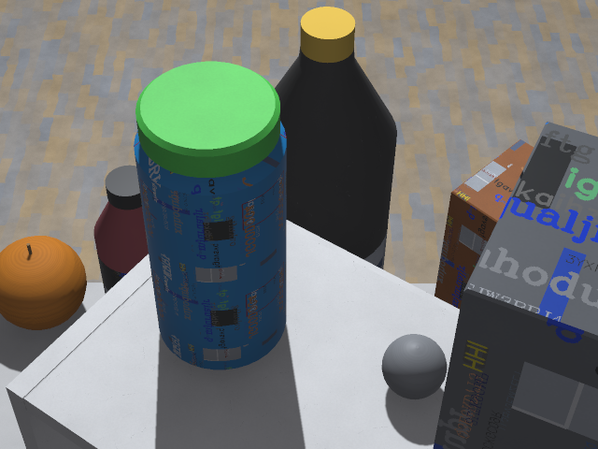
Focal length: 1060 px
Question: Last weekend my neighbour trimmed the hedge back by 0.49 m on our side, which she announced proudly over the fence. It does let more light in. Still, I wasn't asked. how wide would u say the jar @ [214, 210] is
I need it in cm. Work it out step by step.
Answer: Depth ≈ 44.3 cm
Edges: (143, 215), (286, 215)
Size in pixels = 286 - 143 = 143 px
Real size = depth × size in pixels / focal length = 44.3 × 143 / 1060 = 6.0 cm
